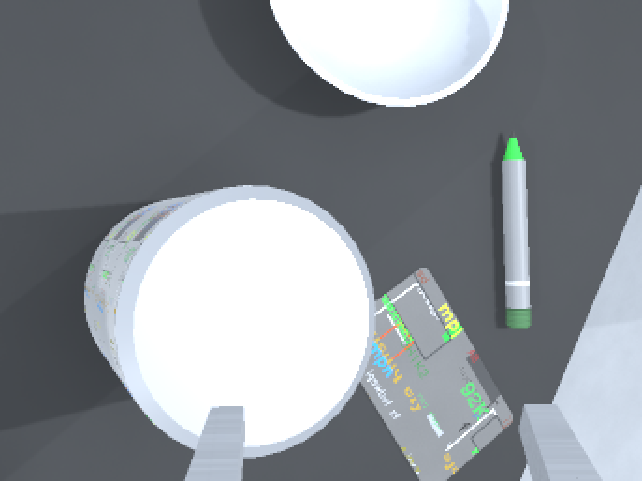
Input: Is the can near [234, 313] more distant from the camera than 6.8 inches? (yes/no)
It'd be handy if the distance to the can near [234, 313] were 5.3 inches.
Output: yes
